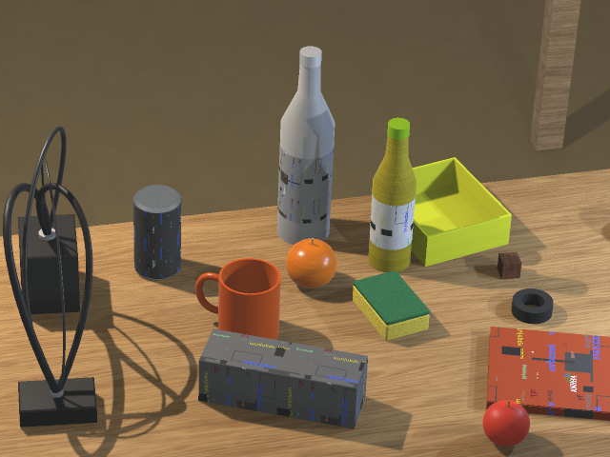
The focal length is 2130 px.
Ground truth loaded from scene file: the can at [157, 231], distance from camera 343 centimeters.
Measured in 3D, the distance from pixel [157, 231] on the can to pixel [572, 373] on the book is 70 centimeters.
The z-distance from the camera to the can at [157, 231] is 343 centimeters.
